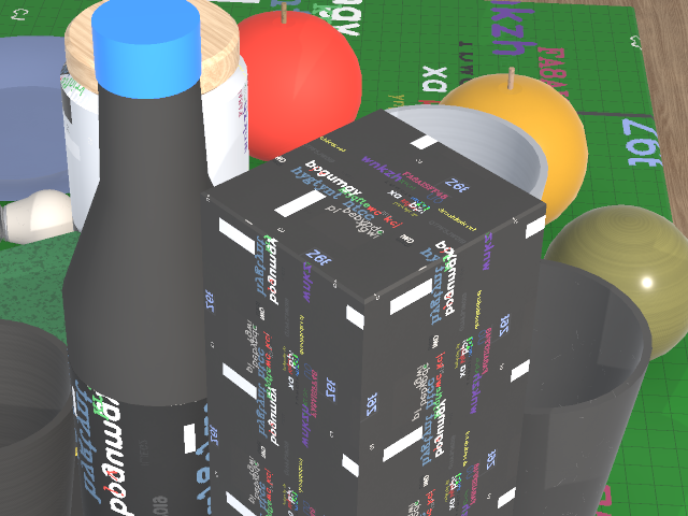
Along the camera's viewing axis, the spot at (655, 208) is 81.3cm out.
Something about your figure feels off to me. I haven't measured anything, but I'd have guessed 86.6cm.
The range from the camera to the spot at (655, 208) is 81.3cm.
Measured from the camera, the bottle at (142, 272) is 49.8cm away.
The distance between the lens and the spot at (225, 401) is 49.8cm.
